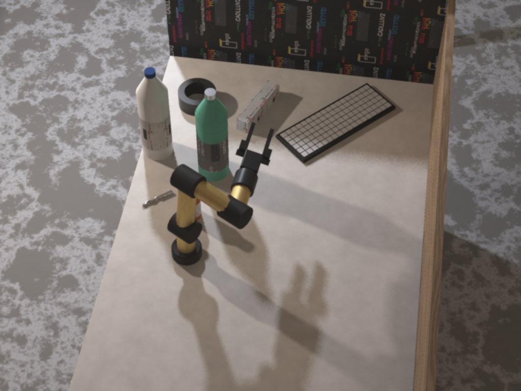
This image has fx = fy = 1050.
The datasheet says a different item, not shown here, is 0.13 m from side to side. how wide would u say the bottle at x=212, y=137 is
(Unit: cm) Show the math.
Distance ≈ 285.9 cm
Opposite edges: (196, 135), (227, 133)
Size in pixels = √((227 - 196)² + (135 - 133)²) = 31 px
True size = distance × size in pixels / focal length = 285.9 × 31 / 1050 = 8.4 cm
